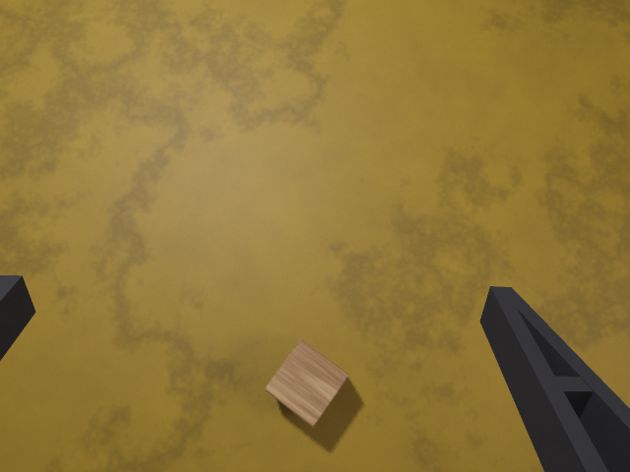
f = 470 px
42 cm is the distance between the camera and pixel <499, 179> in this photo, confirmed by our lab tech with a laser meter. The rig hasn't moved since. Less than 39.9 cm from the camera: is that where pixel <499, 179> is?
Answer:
no
